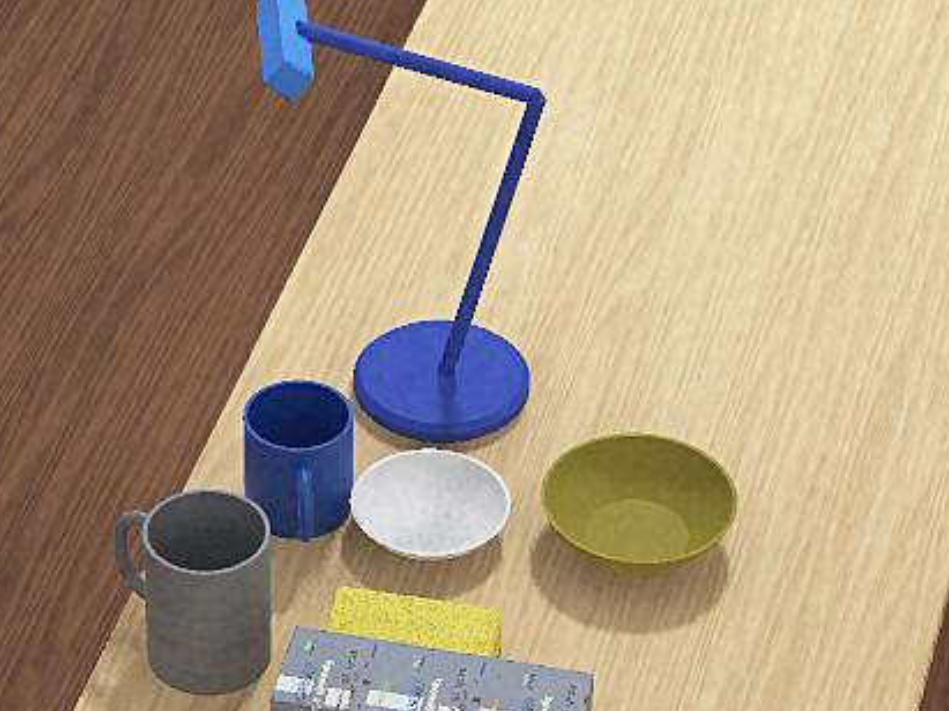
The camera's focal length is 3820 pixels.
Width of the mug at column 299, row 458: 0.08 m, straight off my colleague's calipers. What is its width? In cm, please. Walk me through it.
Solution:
True size: about 8.0 cm (from the question)
There's nothing to calculate: the width is 8.0 cm.
